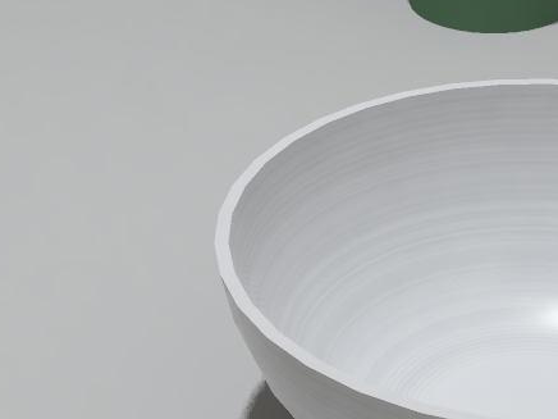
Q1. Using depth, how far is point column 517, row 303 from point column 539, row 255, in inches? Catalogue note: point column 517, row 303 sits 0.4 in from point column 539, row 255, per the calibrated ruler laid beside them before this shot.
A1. 0.4 in

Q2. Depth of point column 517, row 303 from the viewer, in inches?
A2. 12 in

